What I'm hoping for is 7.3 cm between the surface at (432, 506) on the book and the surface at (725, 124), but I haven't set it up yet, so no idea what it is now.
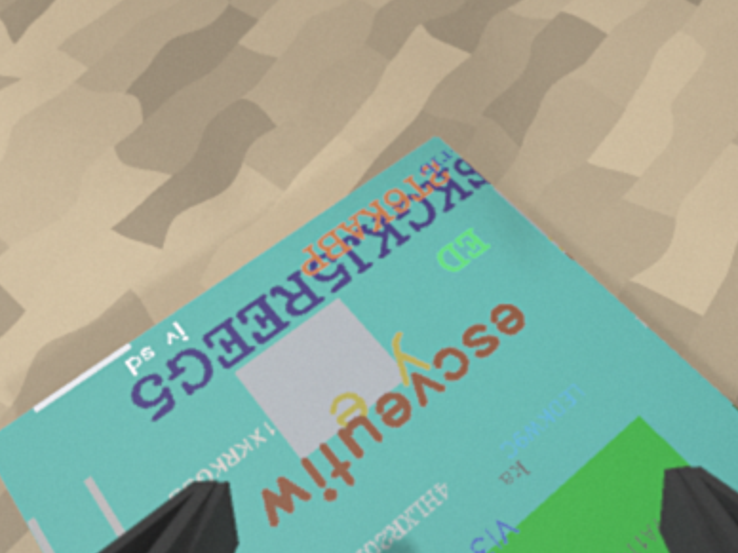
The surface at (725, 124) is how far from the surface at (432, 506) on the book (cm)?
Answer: 13.5
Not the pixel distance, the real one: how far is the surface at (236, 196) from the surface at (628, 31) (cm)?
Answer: 12.7
